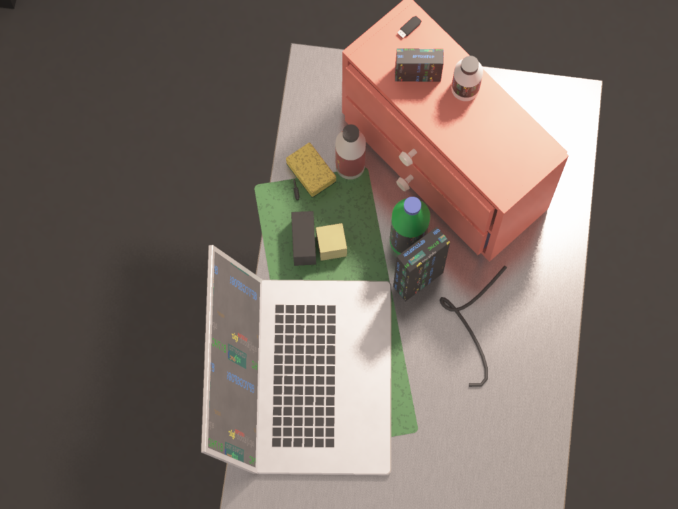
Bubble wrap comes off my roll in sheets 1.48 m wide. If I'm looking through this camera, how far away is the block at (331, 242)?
2.95 m
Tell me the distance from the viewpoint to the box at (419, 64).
2.73 m
